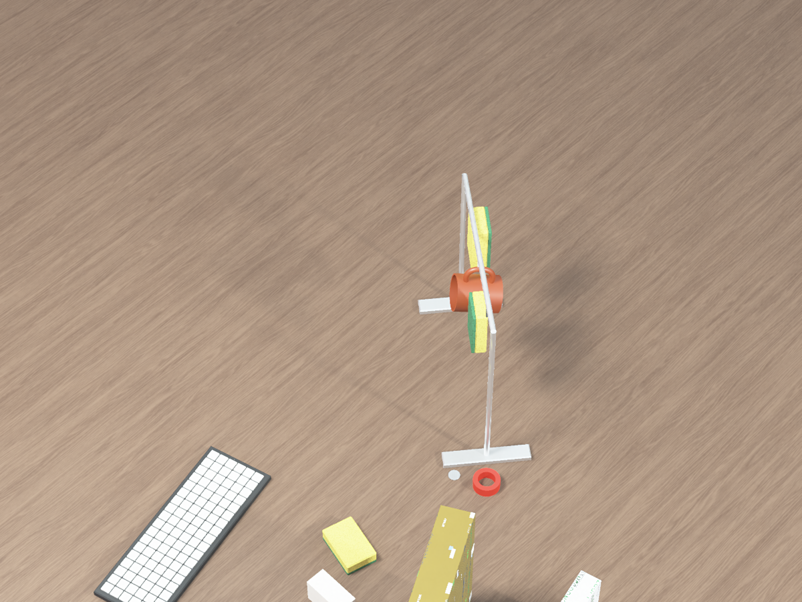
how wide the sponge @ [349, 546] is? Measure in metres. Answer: Something like 0.06 m.
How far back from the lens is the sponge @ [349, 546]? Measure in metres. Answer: Roughly 3.44 m.
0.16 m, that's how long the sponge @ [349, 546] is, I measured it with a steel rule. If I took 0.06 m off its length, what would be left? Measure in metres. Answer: Going by the figure you gave, it's 0.1 m.
